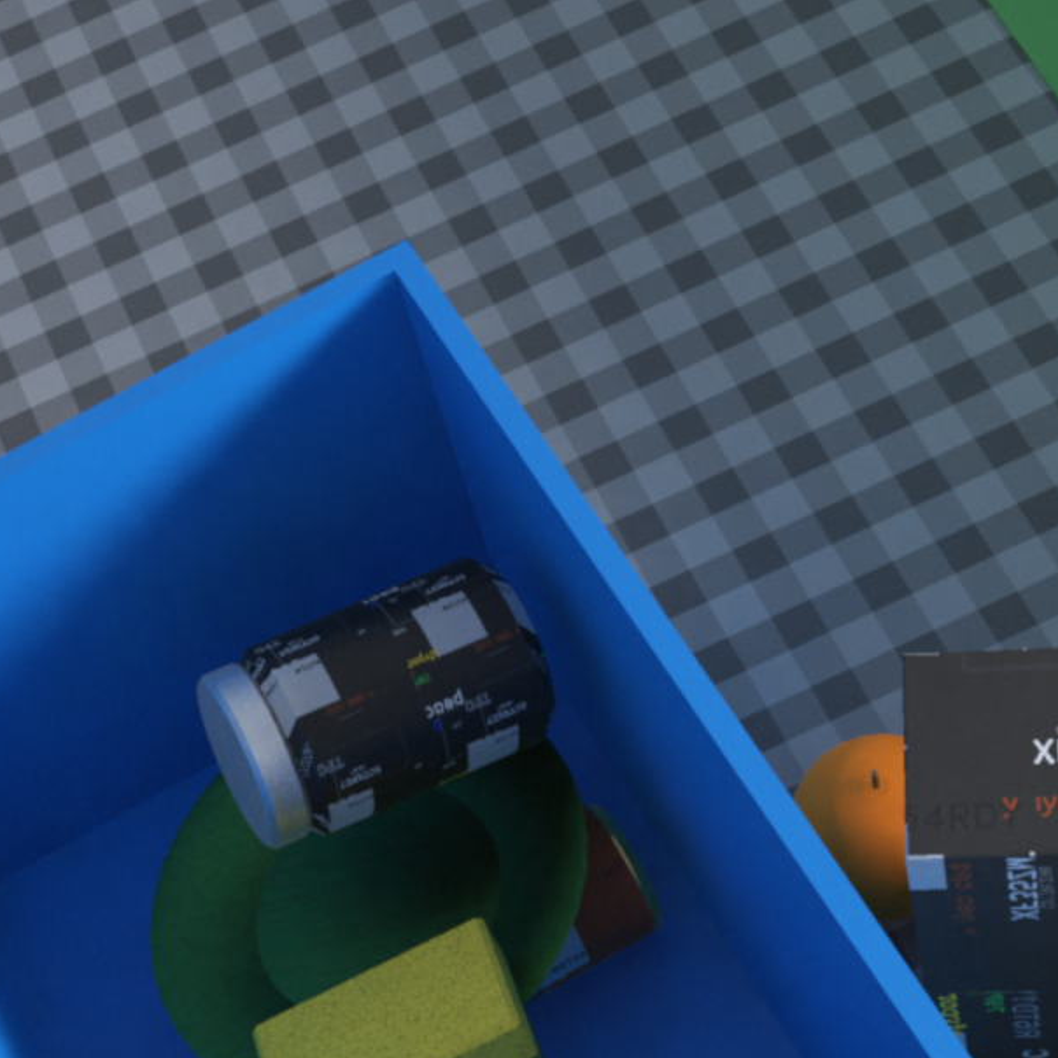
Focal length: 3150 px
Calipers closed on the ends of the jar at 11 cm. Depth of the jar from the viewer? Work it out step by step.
True size ≈ 11.0 cm (given)
Opposite edges: (221, 770), (535, 635)
Size in pixels = √((535 - 221)² + (770 - 635)²) = 342 px
Distance from the camera = focal length · true size / size in pixels = 3150 · 11.0 / 342 = 101.3 cm
